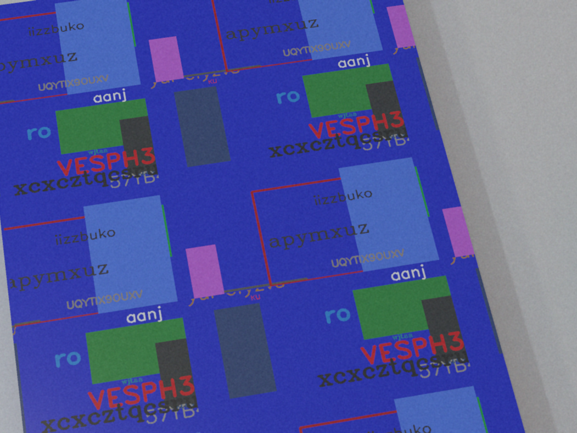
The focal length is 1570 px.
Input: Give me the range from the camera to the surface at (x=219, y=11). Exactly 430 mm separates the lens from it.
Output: 430 mm
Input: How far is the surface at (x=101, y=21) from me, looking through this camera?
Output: 428 mm
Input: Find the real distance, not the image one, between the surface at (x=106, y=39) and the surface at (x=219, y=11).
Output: 32 mm
